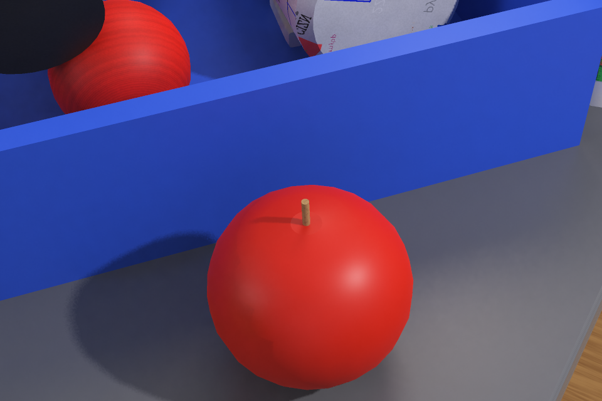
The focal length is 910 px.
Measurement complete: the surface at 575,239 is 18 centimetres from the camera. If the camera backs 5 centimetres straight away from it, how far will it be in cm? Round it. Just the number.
23
